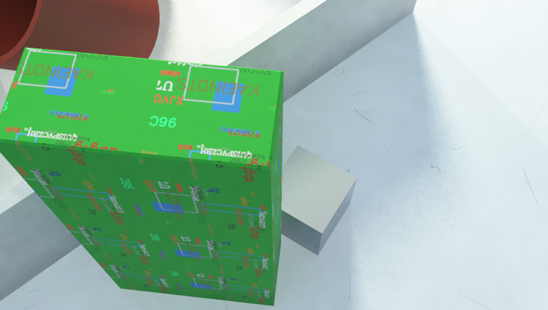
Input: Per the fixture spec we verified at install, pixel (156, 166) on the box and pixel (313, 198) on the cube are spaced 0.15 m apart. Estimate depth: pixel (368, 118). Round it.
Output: Roughly 0.39 m.
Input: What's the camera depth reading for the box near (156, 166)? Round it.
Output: Roughly 0.19 m.
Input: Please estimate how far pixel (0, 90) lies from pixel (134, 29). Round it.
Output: Roughly 0.13 m.
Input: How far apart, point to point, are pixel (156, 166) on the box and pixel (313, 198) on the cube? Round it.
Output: 0.15 m.
